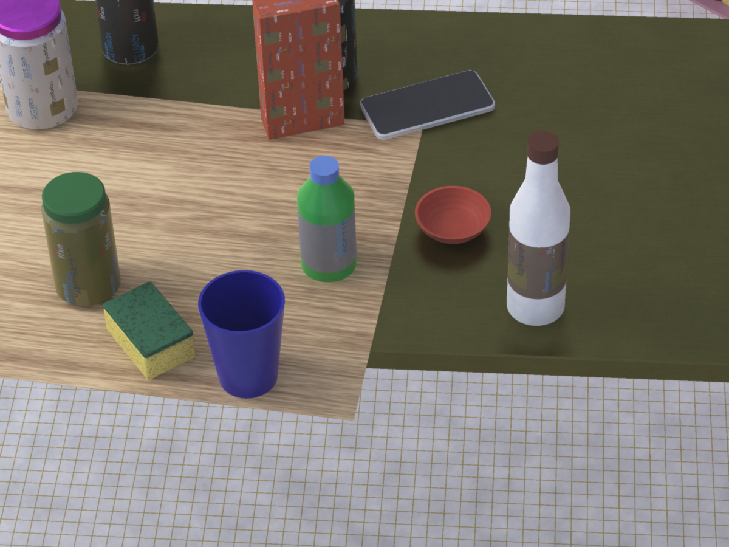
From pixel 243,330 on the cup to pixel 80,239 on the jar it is 0.2 m.
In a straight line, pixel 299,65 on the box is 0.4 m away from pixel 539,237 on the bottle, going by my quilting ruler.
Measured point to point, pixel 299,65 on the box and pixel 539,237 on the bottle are 0.4 m apart.
